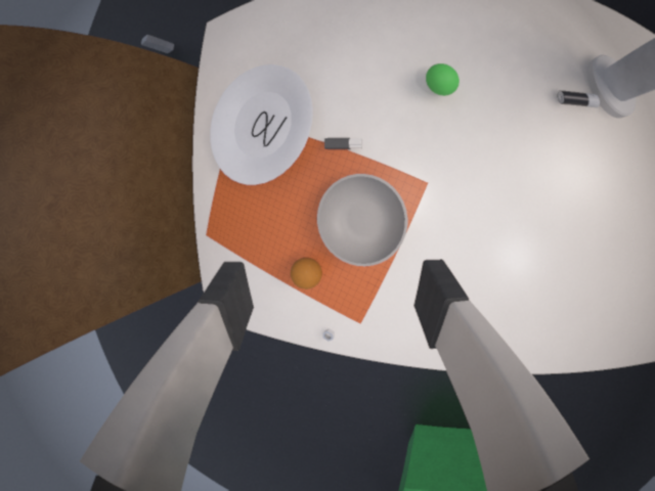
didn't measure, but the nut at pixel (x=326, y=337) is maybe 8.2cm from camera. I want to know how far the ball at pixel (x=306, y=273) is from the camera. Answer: About 31.7cm.
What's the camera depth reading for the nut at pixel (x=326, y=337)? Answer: About 37.1cm.
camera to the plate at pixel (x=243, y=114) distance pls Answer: About 34.1cm.
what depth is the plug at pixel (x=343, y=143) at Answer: About 29.3cm.
